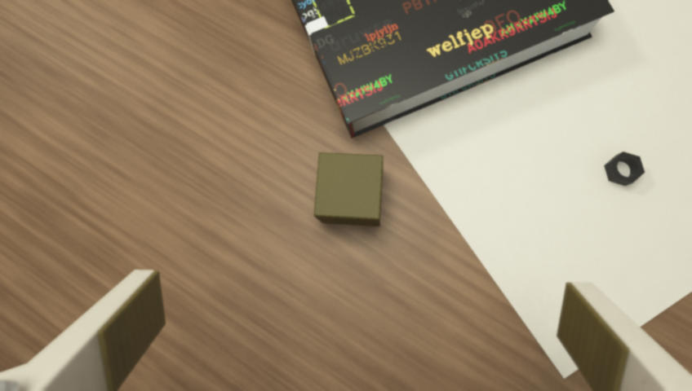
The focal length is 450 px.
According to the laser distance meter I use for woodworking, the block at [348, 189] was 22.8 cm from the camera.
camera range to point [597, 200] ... 24.9 cm
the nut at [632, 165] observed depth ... 24.7 cm
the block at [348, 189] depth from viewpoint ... 22.8 cm
